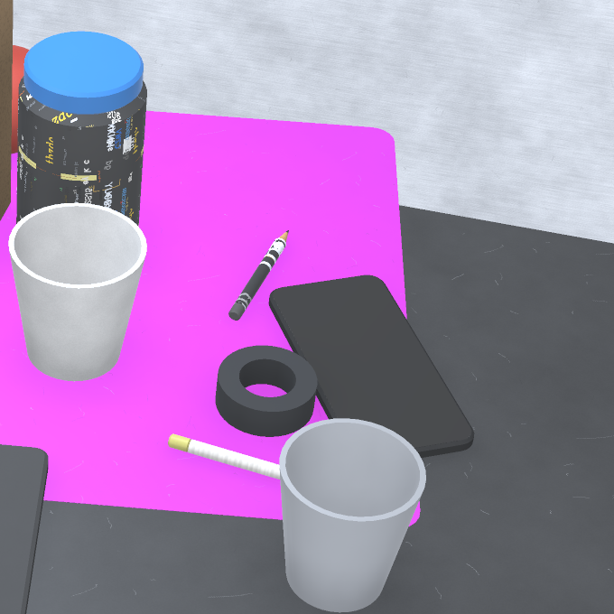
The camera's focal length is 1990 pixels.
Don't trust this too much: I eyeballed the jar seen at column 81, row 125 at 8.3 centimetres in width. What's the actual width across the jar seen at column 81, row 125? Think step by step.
Depth ≈ 115.6 cm
Endpoints: (18, 126), (144, 129)
Size in the image = √((144 − 18)² + (129 − 126)²) = 126 px
True size = depth × size in the image ÷ focal length = 115.6 × 126 ÷ 1990 = 7.3 cm
